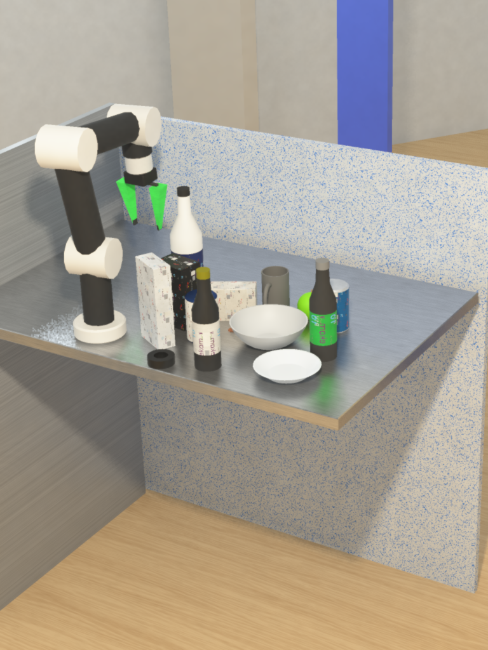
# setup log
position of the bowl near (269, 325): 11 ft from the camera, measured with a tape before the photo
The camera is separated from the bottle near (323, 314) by 10.3 ft.
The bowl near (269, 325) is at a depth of 11 ft.
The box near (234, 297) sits 11.1 ft from the camera.
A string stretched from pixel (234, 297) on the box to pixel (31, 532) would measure 3.5 ft.
